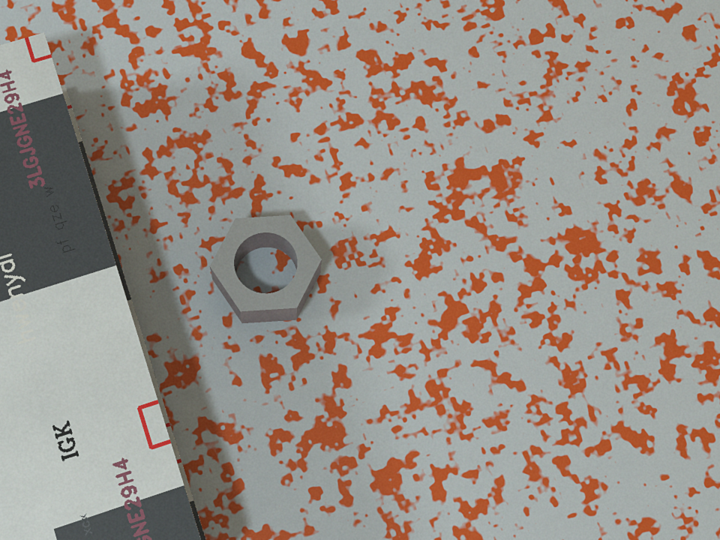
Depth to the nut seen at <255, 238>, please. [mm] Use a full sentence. The nut seen at <255, 238> sits 359 millimeters from the camera.
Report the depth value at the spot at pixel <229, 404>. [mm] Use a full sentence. The distance between the lens and the spot at pixel <229, 404> is 356 millimeters.
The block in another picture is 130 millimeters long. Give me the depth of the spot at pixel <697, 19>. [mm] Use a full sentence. The camera is separated from the spot at pixel <697, 19> by 394 millimeters.
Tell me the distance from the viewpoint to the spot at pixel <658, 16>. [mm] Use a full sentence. The spot at pixel <658, 16> is at a depth of 394 millimeters.
